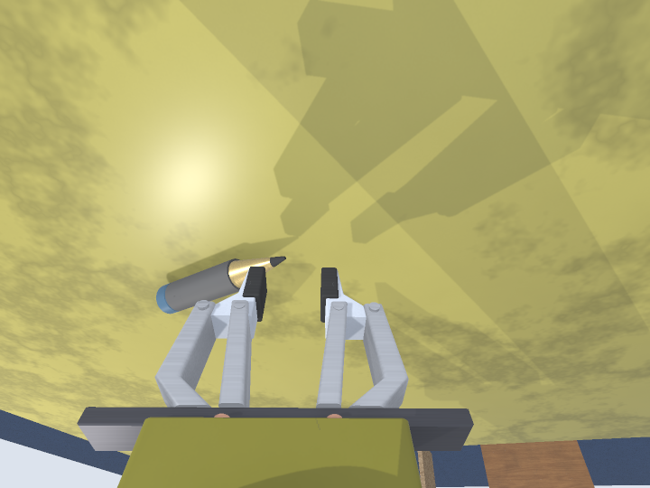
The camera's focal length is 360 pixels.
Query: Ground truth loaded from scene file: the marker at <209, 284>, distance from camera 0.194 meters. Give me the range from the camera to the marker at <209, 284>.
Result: The depth is 0.194 meters.
